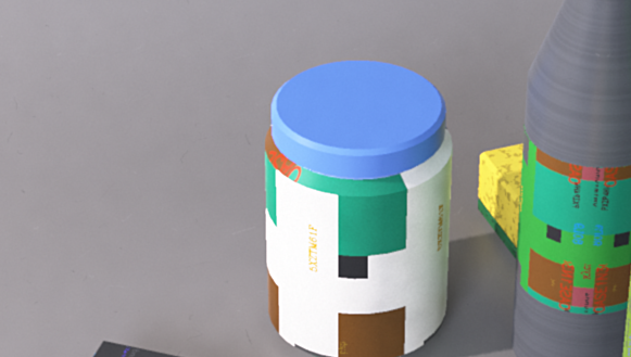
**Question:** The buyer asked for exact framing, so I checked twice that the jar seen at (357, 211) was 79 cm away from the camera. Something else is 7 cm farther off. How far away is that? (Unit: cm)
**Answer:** 86 cm

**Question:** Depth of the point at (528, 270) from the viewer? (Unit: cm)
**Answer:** 81.2 cm

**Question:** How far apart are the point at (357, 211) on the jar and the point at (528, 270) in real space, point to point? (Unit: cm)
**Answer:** 7.2 cm

